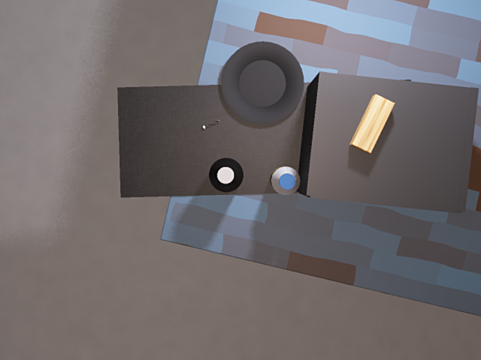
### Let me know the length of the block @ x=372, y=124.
0.1 metres

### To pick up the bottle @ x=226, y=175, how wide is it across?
0.06 metres

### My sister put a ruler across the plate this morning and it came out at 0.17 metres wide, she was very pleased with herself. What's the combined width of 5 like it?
0.85 metres

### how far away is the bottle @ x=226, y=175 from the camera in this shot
1.39 metres

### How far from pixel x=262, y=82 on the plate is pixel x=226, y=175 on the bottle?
0.27 metres

